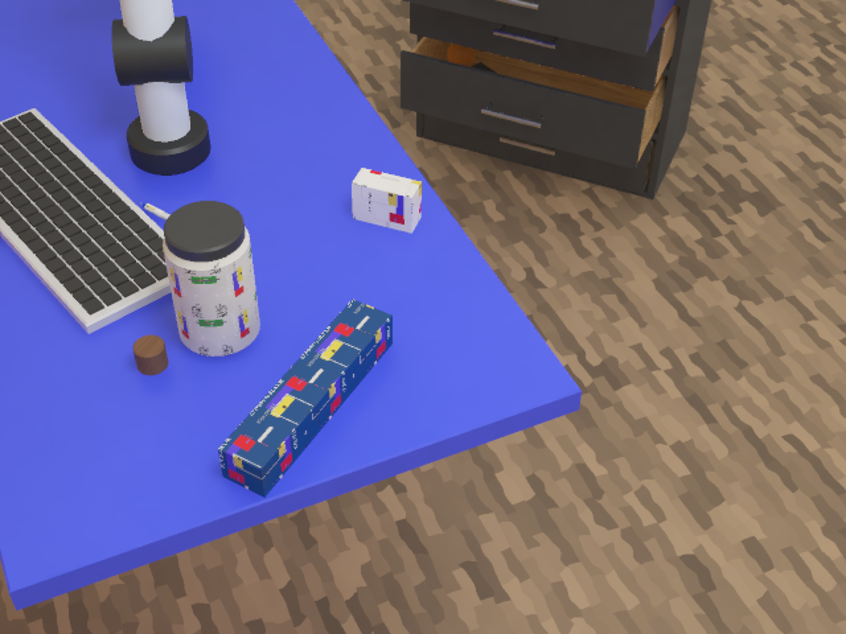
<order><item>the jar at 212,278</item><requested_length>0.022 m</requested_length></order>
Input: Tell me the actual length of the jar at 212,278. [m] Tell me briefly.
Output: Along its longest axis, the jar at 212,278 measures 0.147 m.
